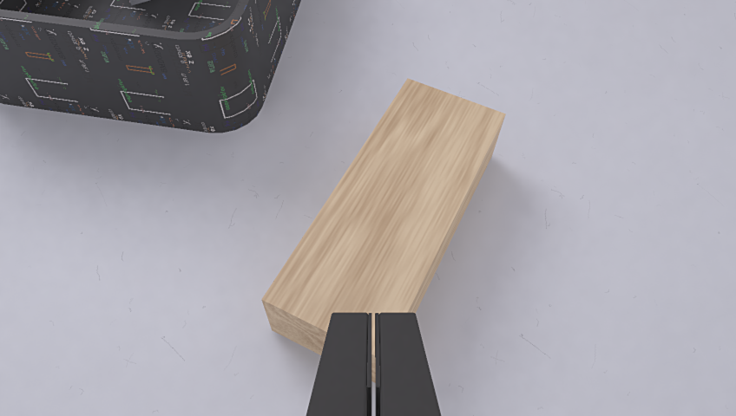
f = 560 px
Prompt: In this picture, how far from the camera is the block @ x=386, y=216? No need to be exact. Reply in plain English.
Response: Along the camera's viewing axis, the block @ x=386, y=216 is 24 cm out.

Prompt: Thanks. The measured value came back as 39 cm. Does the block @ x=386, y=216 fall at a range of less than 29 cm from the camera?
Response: No

